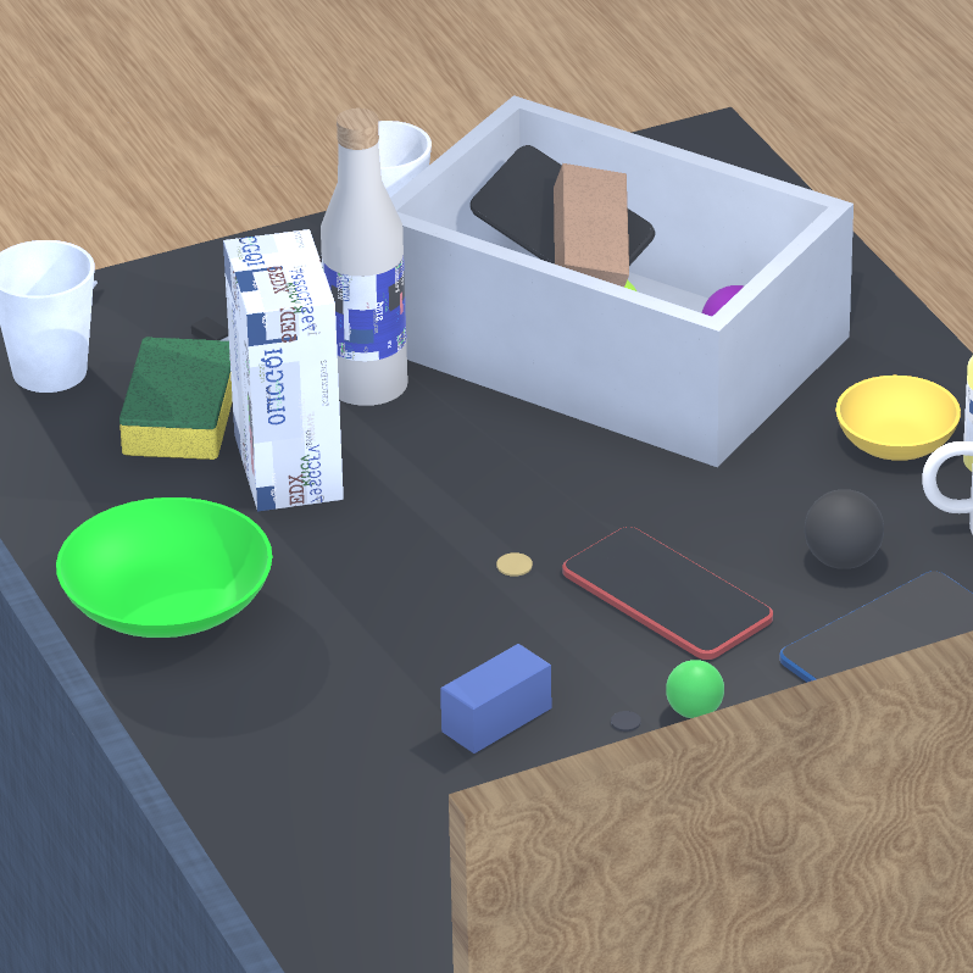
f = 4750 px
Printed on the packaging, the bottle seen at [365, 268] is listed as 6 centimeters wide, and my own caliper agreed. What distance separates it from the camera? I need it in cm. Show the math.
Physical size: about 6.0 cm (given)
Opposite edges: (322, 258), (403, 255)
Size in the image = sqrt((403 - 322)^2 + (258 - 255)^2) = 81 px
Depth = focal length * physical size / size in the image = 4750 * 6.0 / 81 = 351.9 cm
